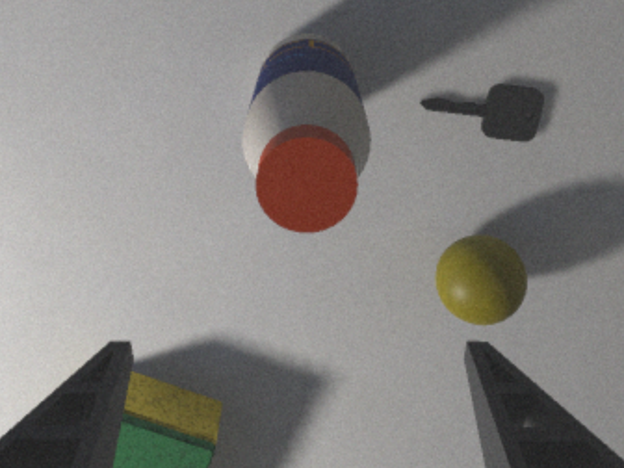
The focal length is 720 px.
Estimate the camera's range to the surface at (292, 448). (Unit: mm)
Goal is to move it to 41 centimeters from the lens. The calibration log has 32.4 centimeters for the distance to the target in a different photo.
Along the camera's viewing axis, the surface at (292, 448) is 422 mm out.

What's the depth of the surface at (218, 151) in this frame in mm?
The camera is separated from the surface at (218, 151) by 346 mm.

